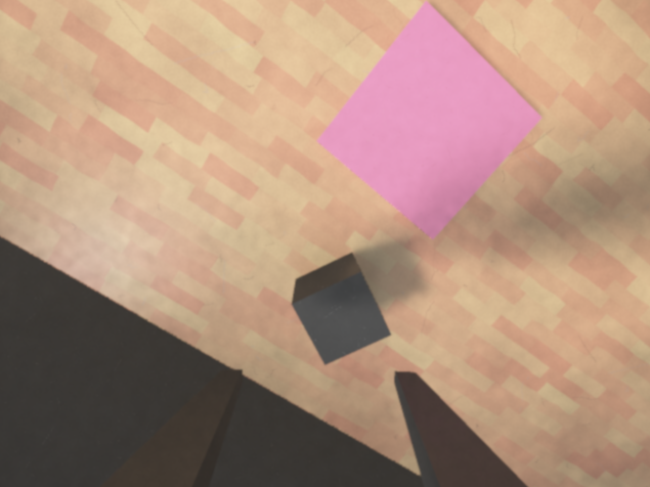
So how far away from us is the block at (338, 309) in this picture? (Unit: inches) 7.3 inches
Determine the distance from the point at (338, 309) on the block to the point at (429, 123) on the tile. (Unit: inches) 4.8 inches
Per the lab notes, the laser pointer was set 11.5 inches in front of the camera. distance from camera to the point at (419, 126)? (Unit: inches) 7.9 inches
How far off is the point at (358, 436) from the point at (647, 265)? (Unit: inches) 9.3 inches
